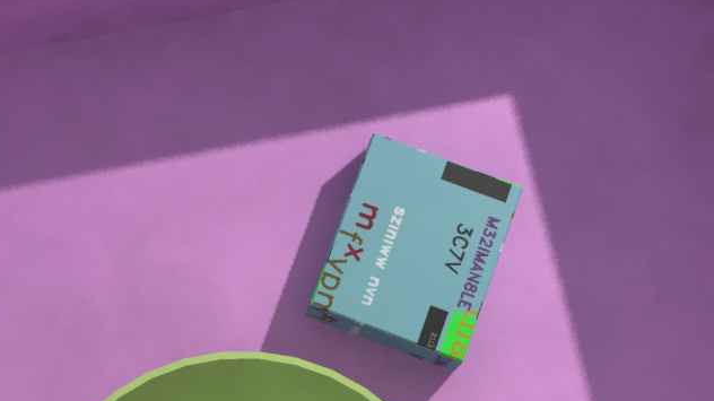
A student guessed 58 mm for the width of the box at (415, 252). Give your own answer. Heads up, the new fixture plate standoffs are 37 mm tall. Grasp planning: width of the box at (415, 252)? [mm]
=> 71 mm
